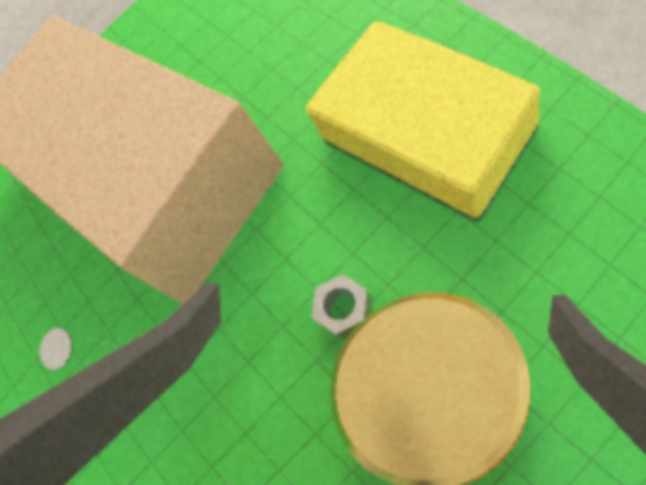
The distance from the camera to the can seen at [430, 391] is 25 cm.
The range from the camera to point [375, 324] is 27 cm.
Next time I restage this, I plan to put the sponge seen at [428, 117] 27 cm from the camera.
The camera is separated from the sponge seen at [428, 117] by 29 cm.
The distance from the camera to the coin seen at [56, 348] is 35 cm.
